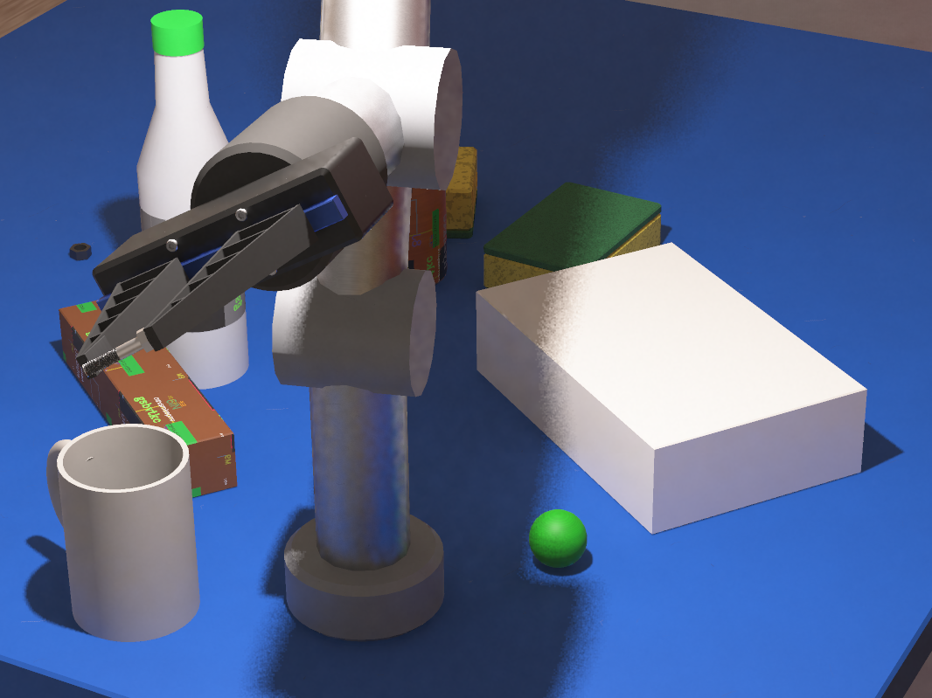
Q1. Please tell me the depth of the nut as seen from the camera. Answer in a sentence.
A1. It's roughly 171 centimeters from the lens.

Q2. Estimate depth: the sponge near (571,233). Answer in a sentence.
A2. The depth is 165 centimeters.

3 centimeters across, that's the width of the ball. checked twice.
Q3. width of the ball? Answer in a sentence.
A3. No need to estimate: it's 3 centimeters.

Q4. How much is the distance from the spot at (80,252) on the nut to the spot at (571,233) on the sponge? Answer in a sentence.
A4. It comes to 32 centimeters.

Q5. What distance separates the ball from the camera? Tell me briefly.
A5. Depth: 131 centimeters.

